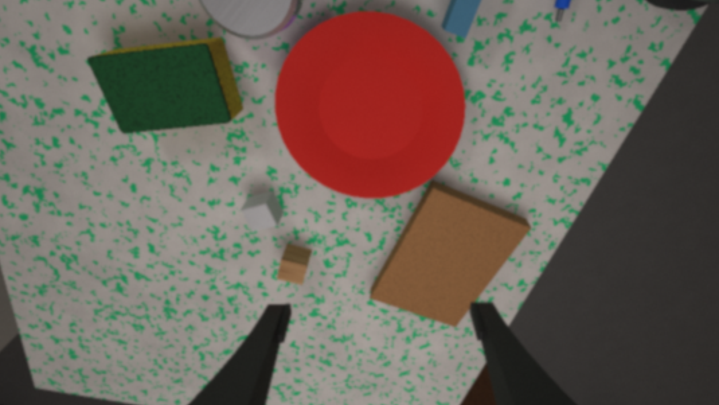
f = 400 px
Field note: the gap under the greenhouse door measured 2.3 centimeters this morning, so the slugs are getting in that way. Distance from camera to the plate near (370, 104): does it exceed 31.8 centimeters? Yes
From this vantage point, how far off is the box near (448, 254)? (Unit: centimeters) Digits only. 46.3
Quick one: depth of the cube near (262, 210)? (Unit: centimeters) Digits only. 43.8
